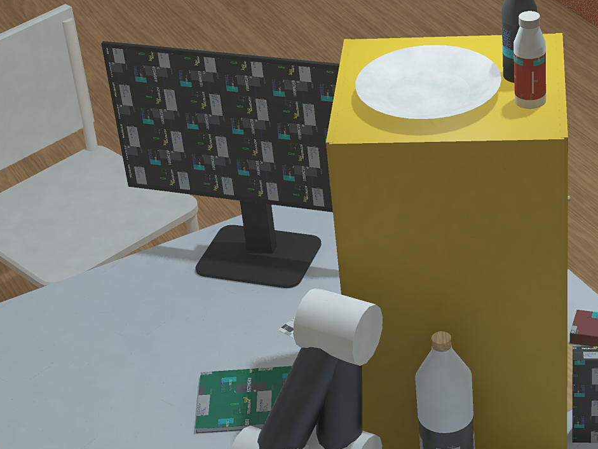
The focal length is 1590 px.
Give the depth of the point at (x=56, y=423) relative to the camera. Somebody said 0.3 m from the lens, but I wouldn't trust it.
roughly 2.8 m

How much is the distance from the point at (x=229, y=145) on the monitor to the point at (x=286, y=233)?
roughly 0.3 m

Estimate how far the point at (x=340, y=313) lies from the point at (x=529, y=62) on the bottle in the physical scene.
roughly 0.5 m

